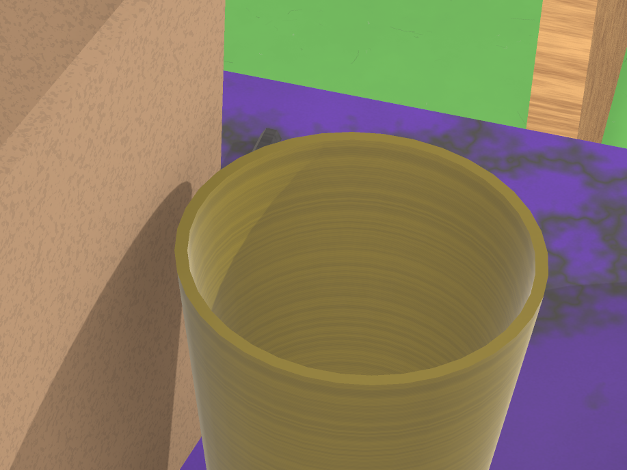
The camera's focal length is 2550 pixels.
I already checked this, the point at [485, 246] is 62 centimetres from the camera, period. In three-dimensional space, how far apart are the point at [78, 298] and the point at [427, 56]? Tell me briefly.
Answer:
The point at [78, 298] and the point at [427, 56] are 179.2 centimetres apart.
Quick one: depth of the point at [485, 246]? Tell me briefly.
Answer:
Relative to the camera, the point at [485, 246] sits at a depth of 62 centimetres.
